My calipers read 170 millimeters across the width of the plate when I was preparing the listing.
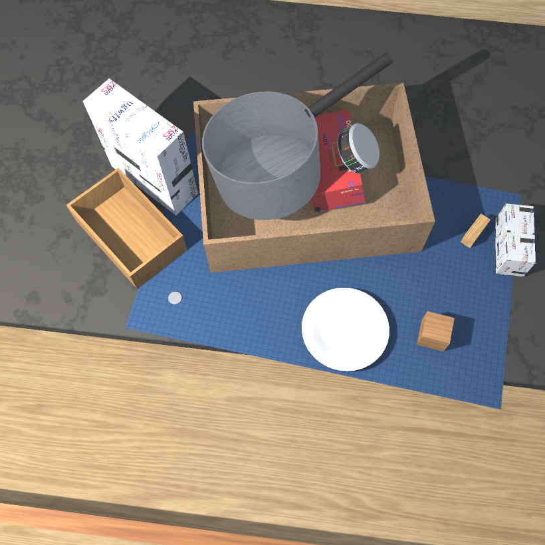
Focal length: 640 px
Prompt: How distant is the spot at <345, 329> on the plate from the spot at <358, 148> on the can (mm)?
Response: 353 mm

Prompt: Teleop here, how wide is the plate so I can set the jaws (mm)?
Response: 170 mm

